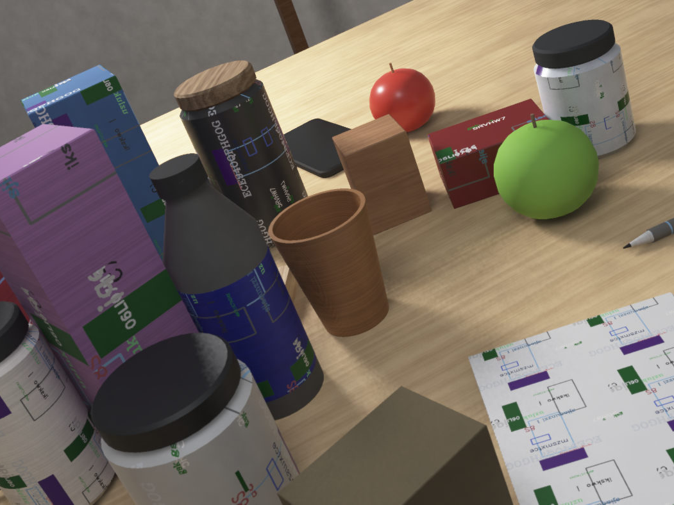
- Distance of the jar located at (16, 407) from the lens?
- About 0.468 m
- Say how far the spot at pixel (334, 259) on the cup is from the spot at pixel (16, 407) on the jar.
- About 0.207 m
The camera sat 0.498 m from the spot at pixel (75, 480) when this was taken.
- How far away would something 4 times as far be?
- 1.992 m
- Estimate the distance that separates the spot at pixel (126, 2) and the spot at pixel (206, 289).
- About 2.943 m
